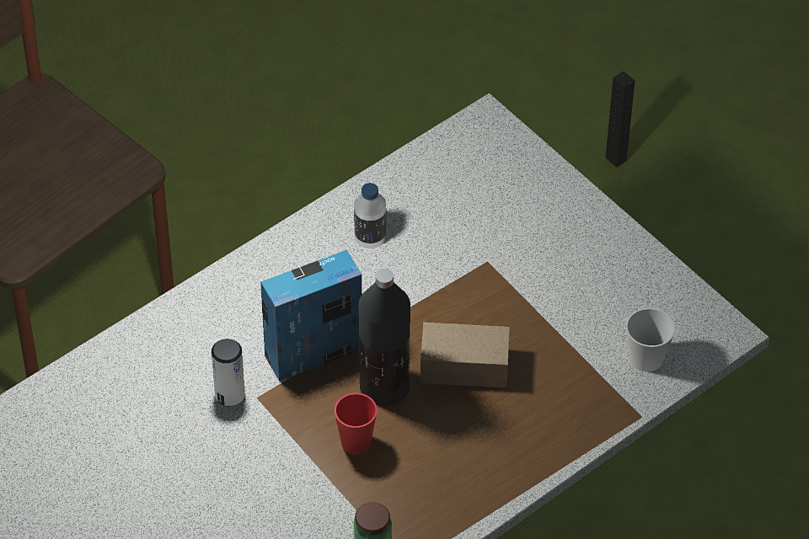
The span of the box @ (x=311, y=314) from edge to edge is 0.2 m.
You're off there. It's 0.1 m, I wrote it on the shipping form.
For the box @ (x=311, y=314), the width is 0.1 m.
